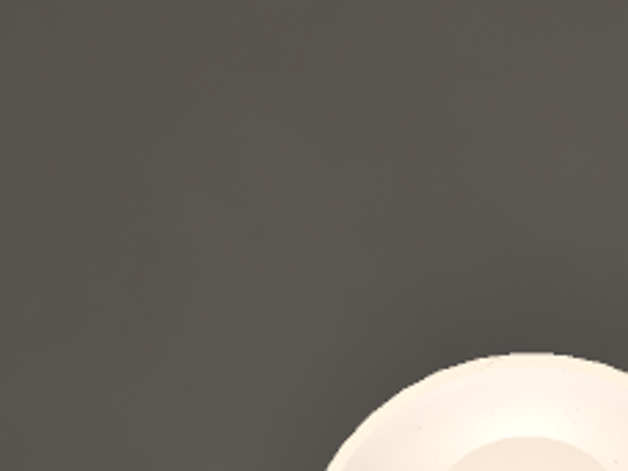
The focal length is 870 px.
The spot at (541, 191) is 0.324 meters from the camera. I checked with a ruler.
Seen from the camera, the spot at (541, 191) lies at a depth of 0.324 meters.
